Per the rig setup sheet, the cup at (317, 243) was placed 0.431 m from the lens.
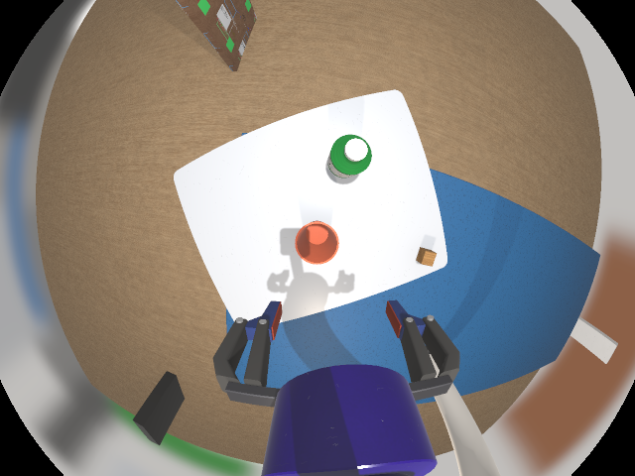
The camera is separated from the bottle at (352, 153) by 0.266 m.
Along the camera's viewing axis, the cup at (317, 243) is 0.431 m out.
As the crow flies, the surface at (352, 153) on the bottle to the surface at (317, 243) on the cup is 0.21 m.
